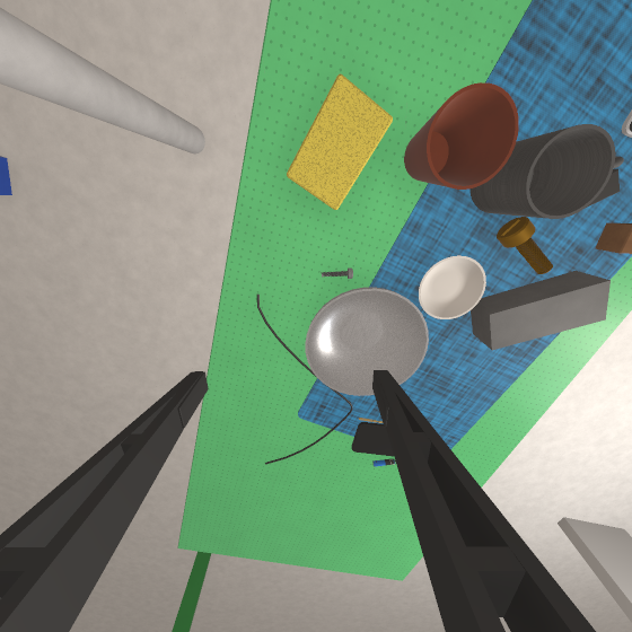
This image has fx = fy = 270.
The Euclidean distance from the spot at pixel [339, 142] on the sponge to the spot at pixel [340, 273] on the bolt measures 6 inches.
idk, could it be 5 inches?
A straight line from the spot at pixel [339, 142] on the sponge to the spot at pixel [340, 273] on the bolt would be 6 inches long.
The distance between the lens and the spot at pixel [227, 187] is 41 inches.
